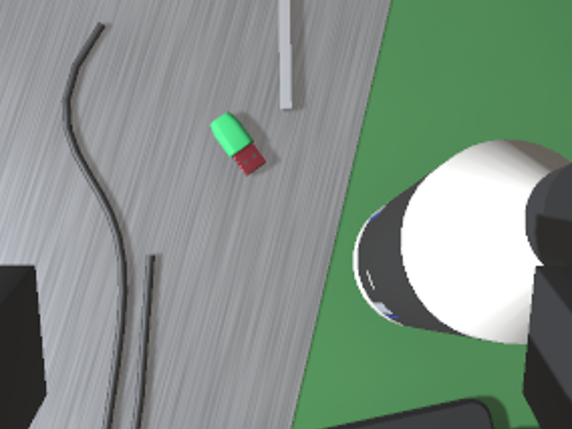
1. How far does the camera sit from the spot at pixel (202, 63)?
15.2 inches
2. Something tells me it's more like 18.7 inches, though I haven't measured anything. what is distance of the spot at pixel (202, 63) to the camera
15.2 inches
